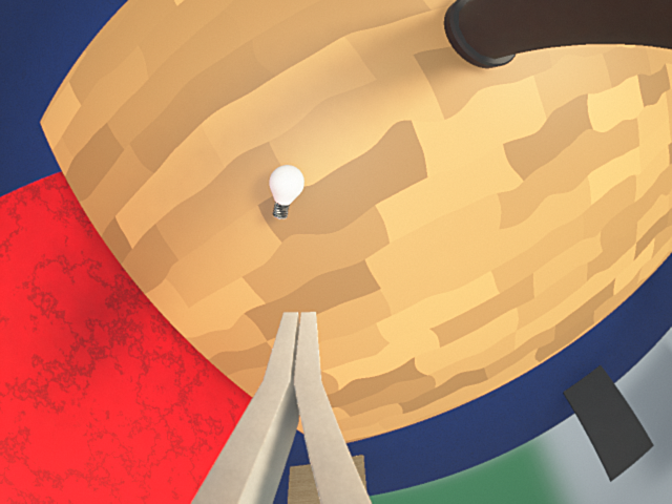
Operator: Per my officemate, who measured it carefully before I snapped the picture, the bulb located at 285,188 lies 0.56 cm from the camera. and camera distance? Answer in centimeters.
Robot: That 0.56 cm doesn't fit this picture. I'd estimate 25.7 cm.
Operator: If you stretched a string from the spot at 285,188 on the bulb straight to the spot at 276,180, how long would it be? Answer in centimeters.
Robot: Roughly 1.2 cm in a straight line.
